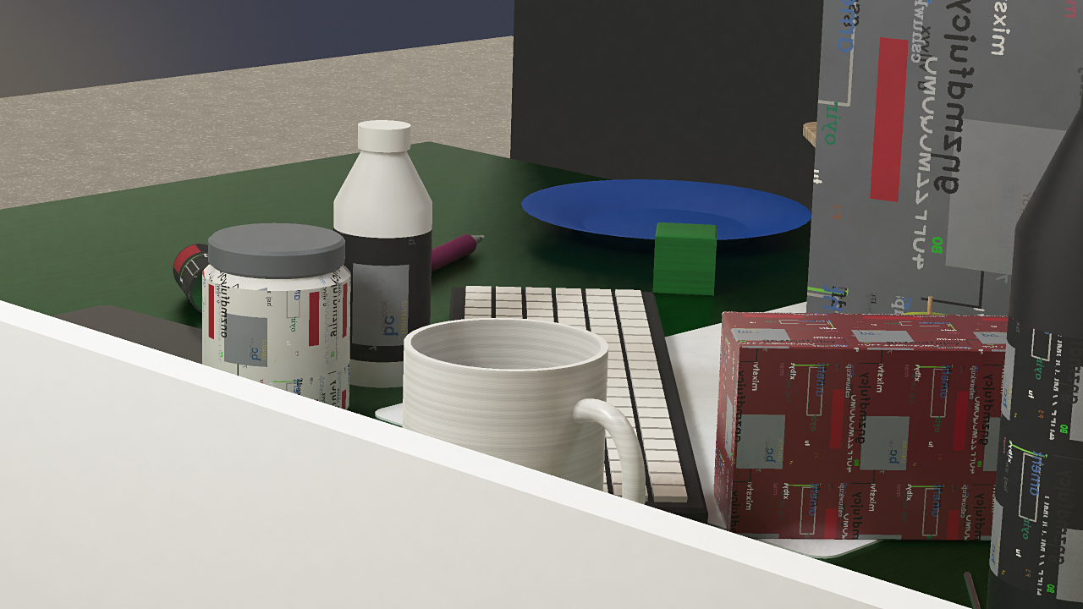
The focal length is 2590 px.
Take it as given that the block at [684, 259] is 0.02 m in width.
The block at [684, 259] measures 0.02 m across.
